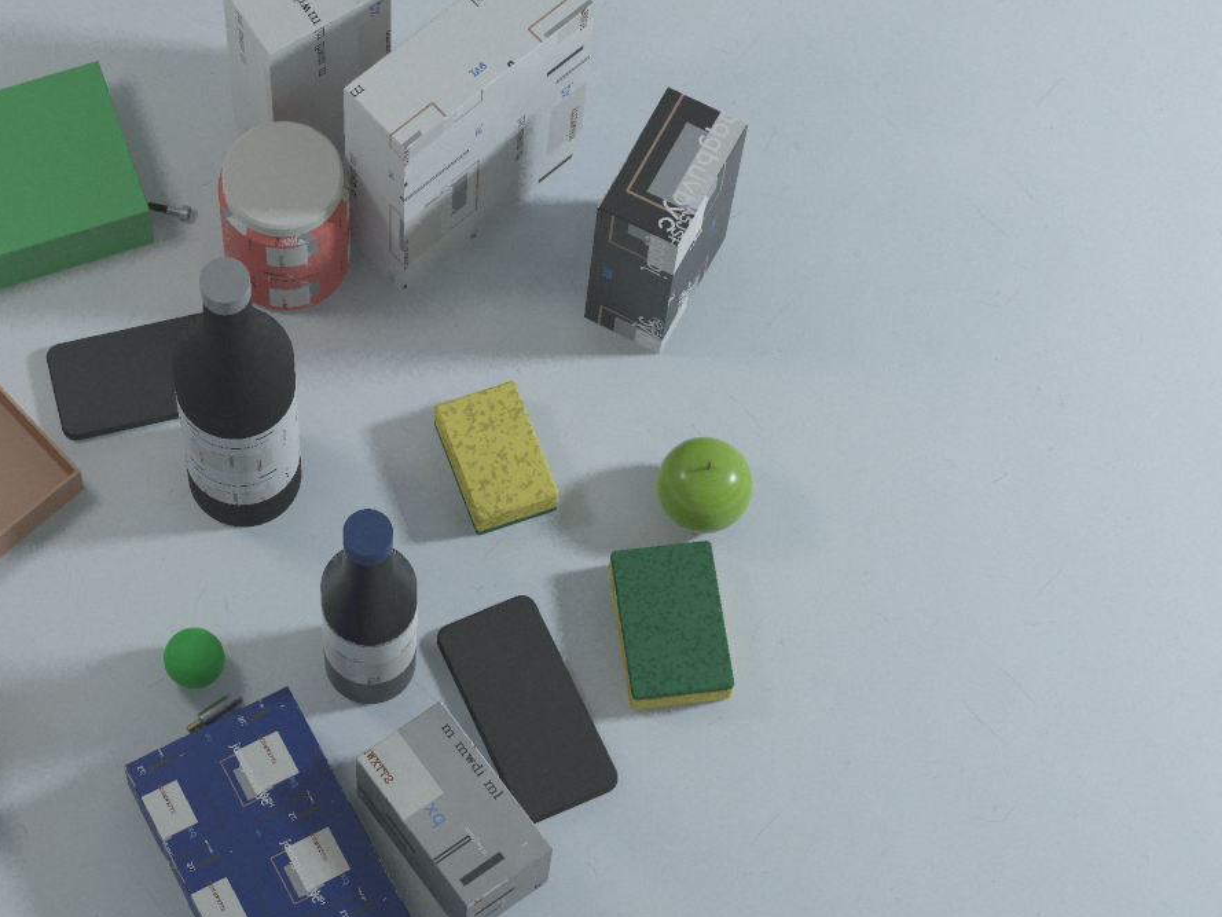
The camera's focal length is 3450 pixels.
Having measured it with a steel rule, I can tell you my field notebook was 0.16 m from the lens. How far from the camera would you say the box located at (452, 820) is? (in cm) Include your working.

Actual size ≈ 8.1 cm
Opposite edges: (403, 855), (502, 782)
Size in the image = √((502 - 403)² + (855 - 782)²) = 123 px
Distance from the camera = focal length · actual size / size in the image = 3450 · 8.1 / 123 = 227.2 cm
